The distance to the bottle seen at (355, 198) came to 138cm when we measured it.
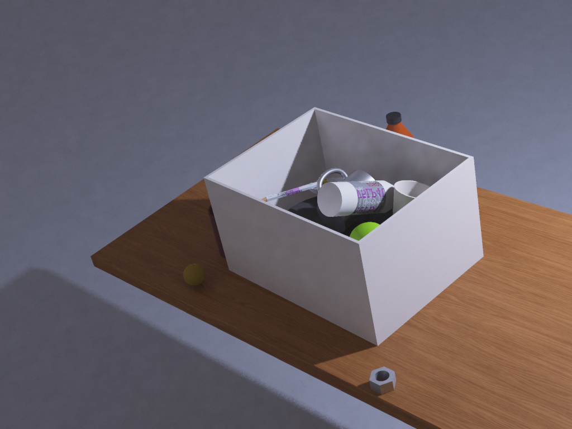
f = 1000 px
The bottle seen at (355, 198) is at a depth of 138cm.
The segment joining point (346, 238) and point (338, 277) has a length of 8cm.
